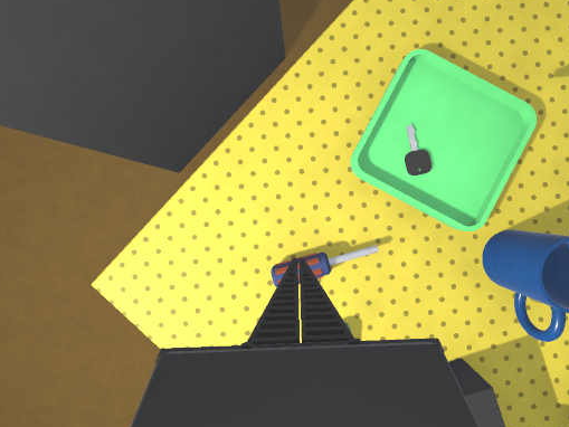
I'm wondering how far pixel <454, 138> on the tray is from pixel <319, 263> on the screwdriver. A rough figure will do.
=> around 20cm
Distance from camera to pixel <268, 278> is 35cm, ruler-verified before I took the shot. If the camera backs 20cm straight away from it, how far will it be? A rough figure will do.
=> 55cm
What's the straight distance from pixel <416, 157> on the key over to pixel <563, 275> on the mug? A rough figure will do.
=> around 19cm
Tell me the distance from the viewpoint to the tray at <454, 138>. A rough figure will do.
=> around 33cm
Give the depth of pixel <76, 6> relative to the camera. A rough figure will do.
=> around 47cm
